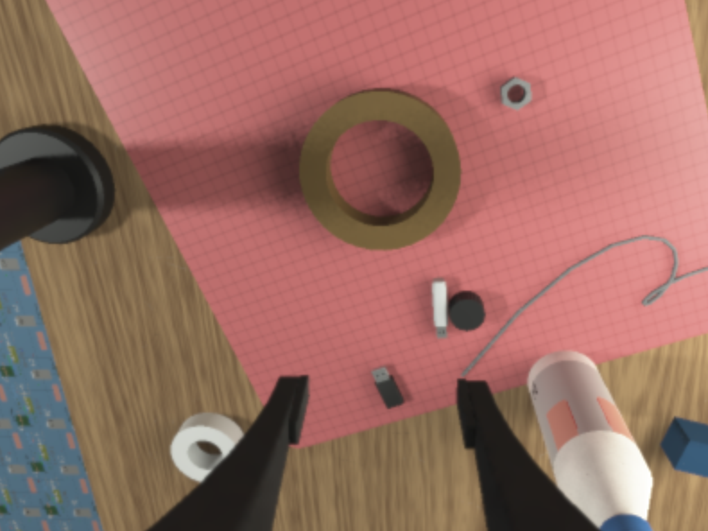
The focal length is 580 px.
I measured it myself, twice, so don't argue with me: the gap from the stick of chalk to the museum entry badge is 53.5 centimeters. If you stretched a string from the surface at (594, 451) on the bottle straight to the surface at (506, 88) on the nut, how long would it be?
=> Roughly 24.2 centimeters.
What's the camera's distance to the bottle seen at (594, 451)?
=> Roughly 36 centimeters.
